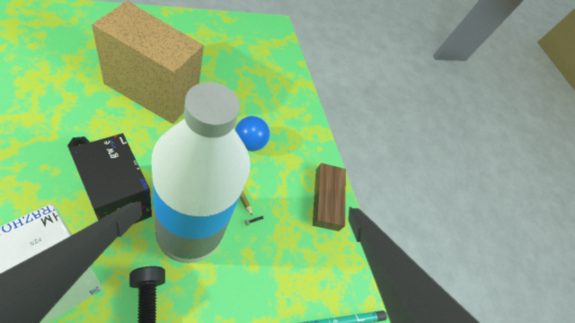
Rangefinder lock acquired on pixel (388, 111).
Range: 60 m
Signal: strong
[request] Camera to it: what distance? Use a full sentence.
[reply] Roughly 60.4 in. The 60 m figure must have the wrong number or unit.
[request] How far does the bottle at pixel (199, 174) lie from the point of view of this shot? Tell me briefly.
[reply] Close to 8.7 in.
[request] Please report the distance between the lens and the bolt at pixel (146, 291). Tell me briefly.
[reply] It's 12.3 in away.
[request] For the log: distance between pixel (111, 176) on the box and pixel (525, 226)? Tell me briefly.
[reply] The distance is about 62.4 in.
